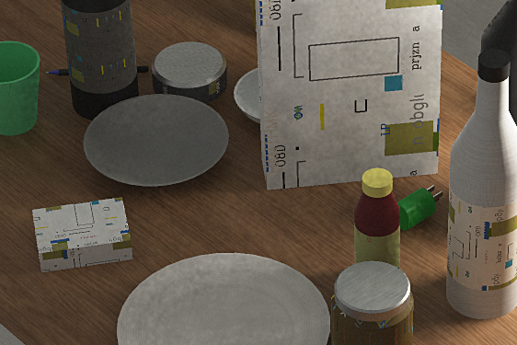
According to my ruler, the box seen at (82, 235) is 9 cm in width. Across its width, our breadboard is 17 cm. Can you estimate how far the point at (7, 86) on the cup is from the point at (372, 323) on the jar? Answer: roughly 52 cm
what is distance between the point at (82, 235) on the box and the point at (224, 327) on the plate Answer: roughly 18 cm
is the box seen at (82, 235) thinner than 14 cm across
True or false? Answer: true
